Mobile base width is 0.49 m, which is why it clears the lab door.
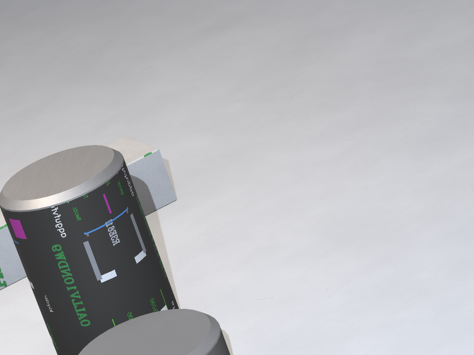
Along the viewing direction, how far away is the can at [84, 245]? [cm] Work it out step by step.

True span ~ 7.3 cm
Opposite edges: (26, 274), (148, 227)
Apparent span = sqrt((148 - 26)**2 + (274 - 227)**2) = 131 px
Focal length ~ 2580 px
Distance from the camera = focal length * true span / apparent span = 2580 * 7.3 / 131 = 143.8 cm
